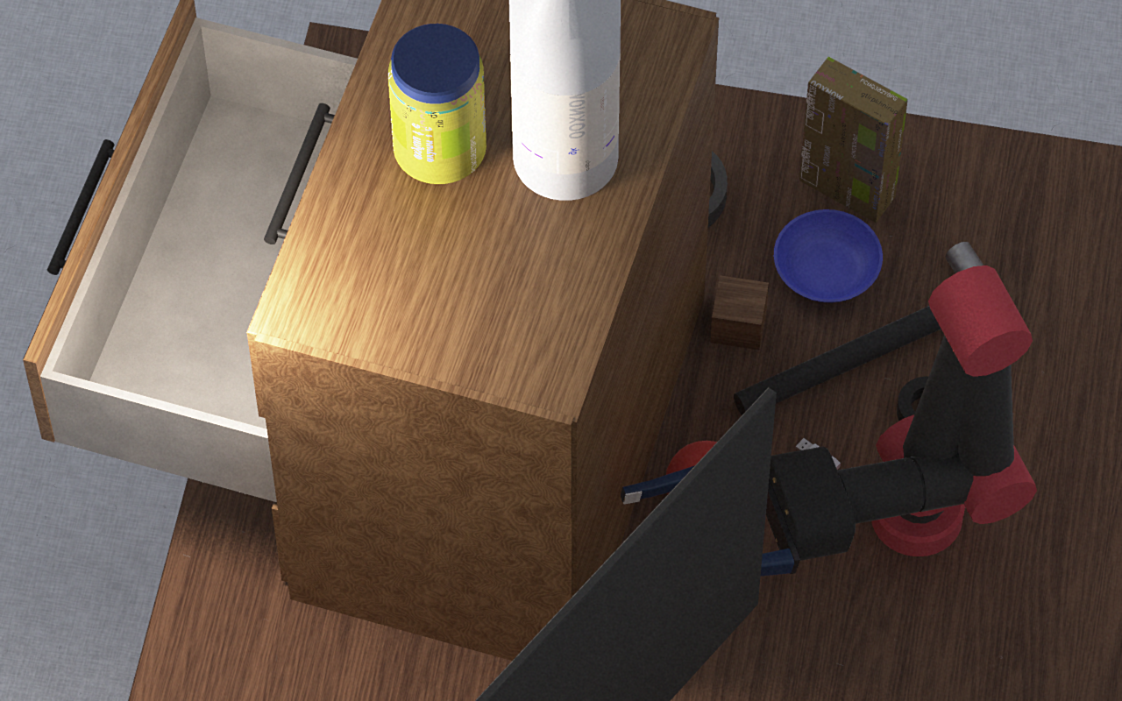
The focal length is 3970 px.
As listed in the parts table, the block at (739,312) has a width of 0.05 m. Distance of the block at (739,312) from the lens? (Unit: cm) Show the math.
True size = 5.0 cm (your figure)
Edges: (714, 308), (764, 316)
Size in the image = √((764 − 714)² + (316 − 308)²) = 51 px
Distance = focal length × true size / size in the image = 3970 × 5.0 / 51 = 389.2 cm
